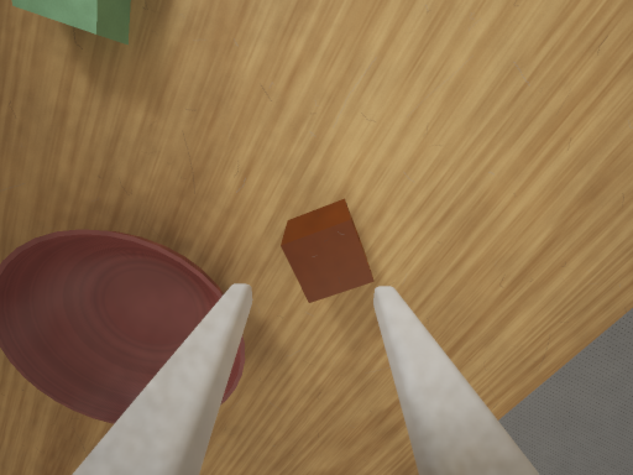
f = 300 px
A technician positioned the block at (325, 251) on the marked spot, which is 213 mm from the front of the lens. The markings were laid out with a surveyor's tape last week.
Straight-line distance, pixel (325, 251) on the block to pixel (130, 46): 198 mm.
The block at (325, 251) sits 213 mm from the camera.
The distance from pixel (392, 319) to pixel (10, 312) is 311 mm.
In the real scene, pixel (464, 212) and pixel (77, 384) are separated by 388 mm, point to point.
